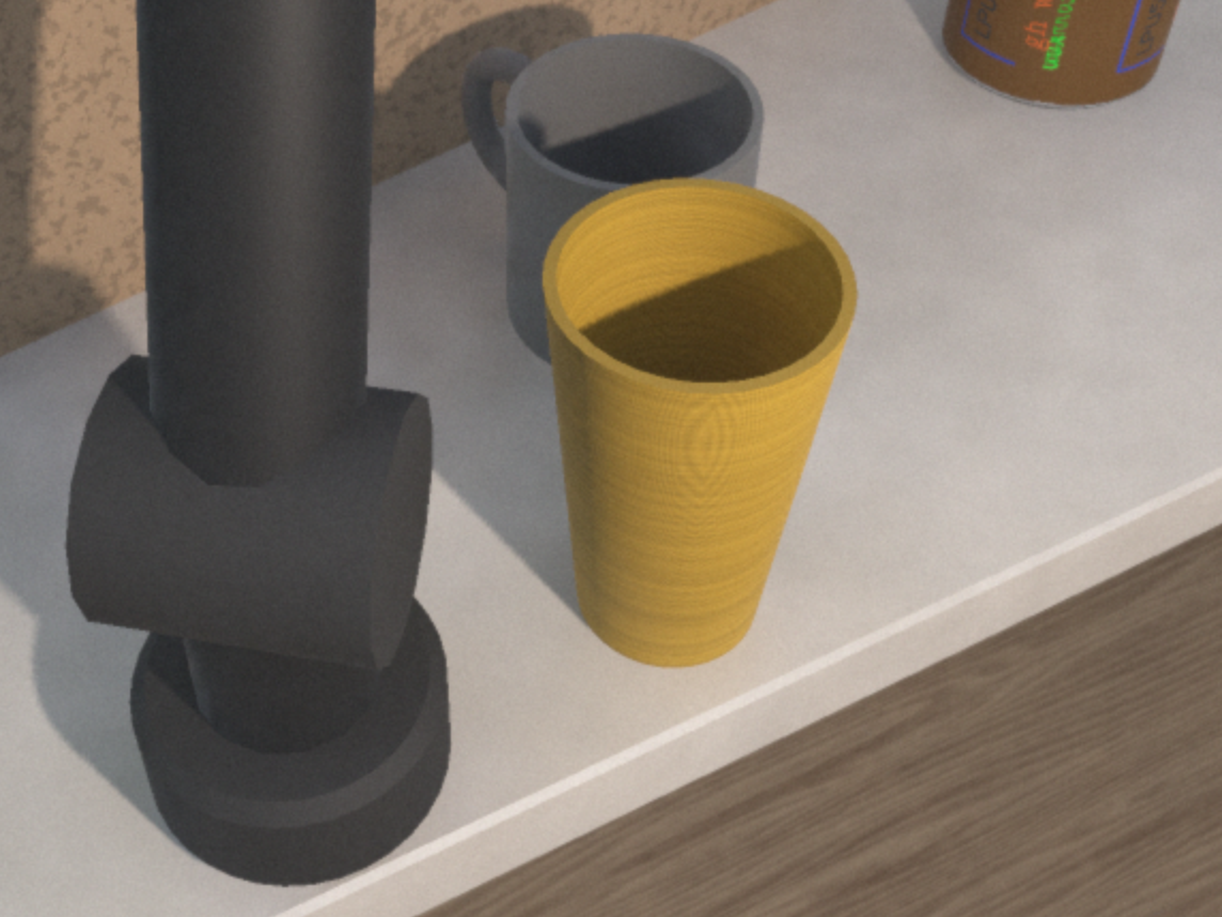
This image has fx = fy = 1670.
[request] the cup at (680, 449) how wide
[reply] about 0.059 m
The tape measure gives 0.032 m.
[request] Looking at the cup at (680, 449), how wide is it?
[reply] 0.032 m
